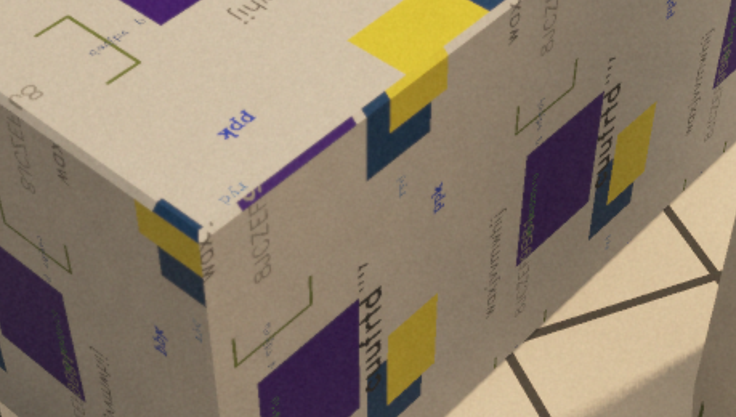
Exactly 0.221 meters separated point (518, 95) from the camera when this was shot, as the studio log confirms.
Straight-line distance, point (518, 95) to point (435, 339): 0.043 meters.
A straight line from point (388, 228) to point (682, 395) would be 0.079 meters long.
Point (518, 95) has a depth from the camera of 0.221 meters.
